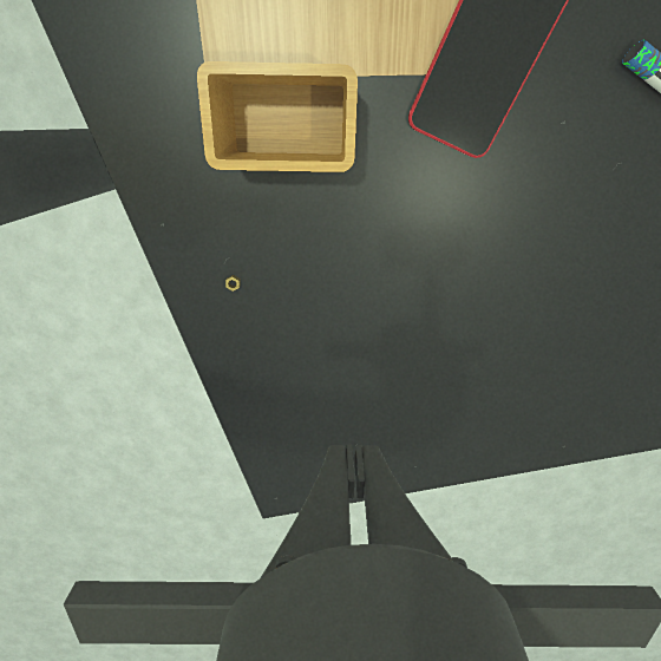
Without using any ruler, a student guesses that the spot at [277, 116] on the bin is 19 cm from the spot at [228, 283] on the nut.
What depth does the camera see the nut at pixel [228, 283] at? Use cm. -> about 41.8 cm
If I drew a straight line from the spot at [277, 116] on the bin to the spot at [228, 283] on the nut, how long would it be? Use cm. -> about 15.8 cm
